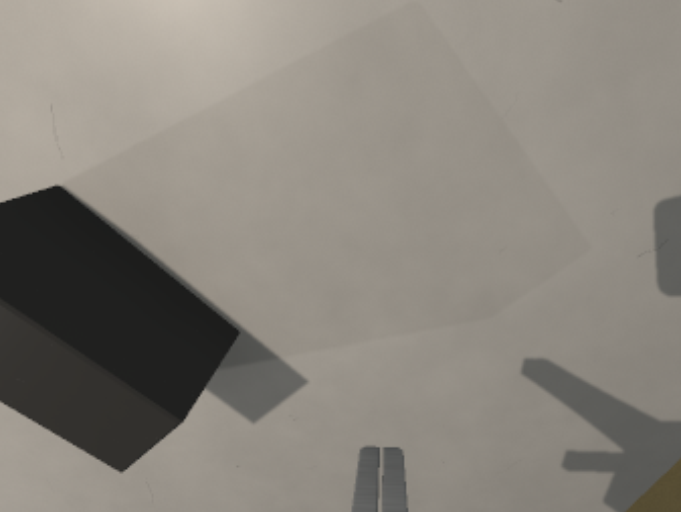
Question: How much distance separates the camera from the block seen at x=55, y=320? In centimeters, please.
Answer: 18 centimetres

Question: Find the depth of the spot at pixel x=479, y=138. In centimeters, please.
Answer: 19.6 centimetres

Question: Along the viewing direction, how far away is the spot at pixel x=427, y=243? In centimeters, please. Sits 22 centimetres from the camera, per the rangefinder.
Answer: 22 centimetres

